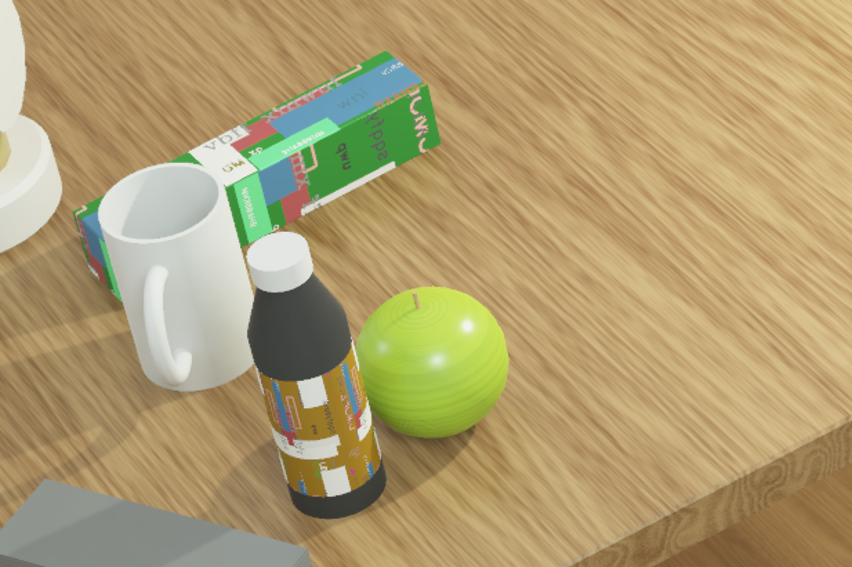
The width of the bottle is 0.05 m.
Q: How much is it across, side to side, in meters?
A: 0.05 m
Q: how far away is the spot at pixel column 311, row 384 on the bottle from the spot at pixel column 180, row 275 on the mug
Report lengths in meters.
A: Around 0.14 m
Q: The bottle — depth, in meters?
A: Around 2.24 m
